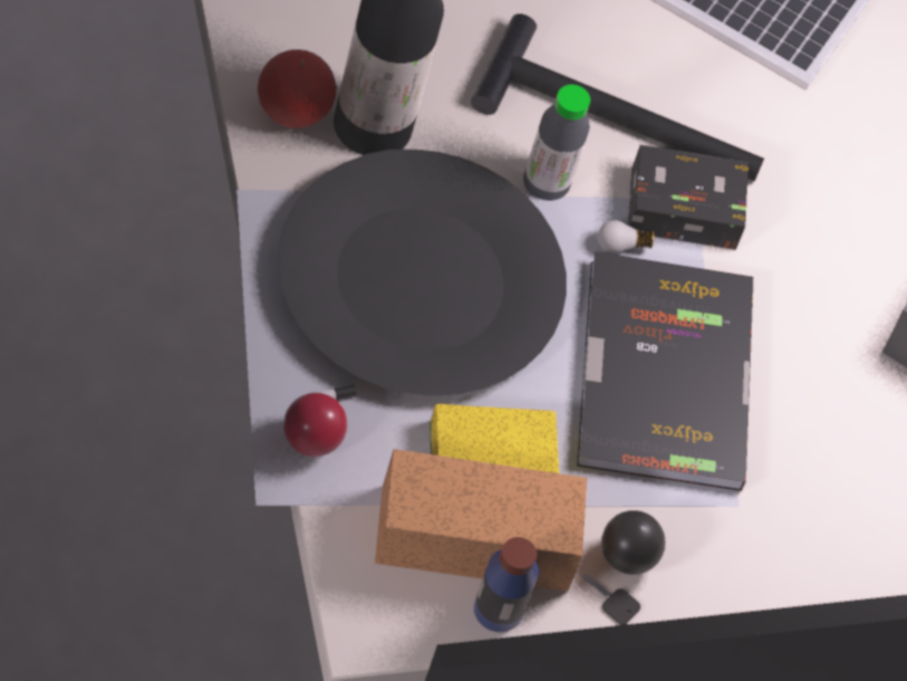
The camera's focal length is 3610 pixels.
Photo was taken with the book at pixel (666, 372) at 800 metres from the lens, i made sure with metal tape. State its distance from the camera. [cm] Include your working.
800 metres can't be right, so I'll go by the picture.
Actual size ≈ 15.4 cm
Opposite edges: (583, 365), (749, 376)
Size in the image = √((749 − 583)² + (376 − 365)²) = 166 px
Distance = focal length × actual size ÷ size in the image = 3610 × 15.4 ÷ 166 = 334.9 cm
